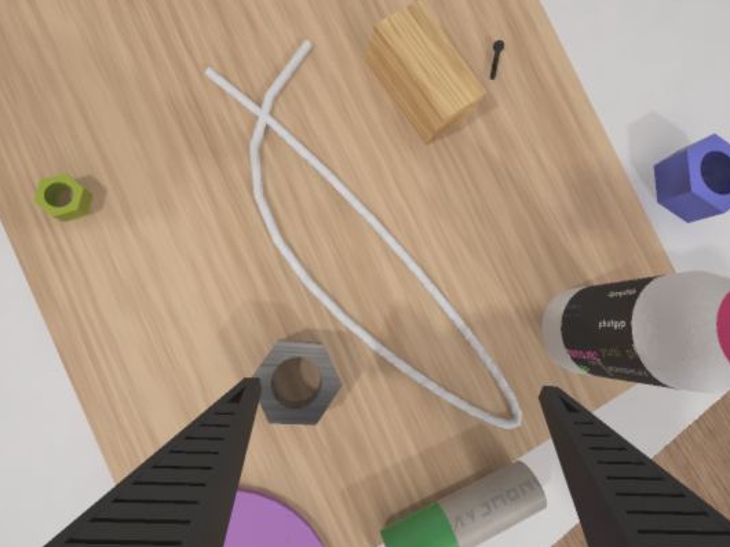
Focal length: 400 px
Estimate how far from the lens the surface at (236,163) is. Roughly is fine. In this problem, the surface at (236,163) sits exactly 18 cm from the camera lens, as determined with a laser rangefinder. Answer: 18 cm
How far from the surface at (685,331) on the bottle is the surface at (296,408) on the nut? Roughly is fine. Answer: About 14 cm
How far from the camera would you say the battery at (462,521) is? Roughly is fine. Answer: About 16 cm
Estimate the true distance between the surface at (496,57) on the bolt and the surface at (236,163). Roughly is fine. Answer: About 14 cm
